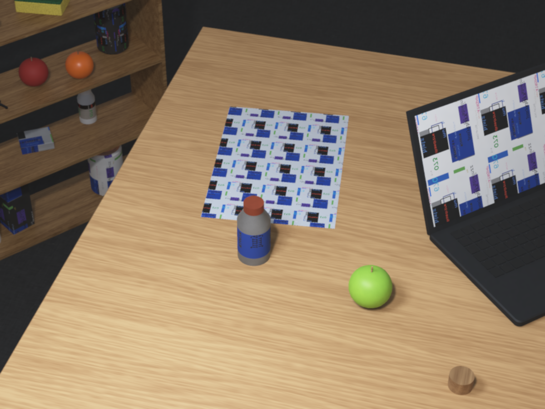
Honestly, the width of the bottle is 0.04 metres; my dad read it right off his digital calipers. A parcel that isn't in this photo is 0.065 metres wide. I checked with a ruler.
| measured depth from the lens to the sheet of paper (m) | 1.55 |
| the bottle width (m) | 0.04 |
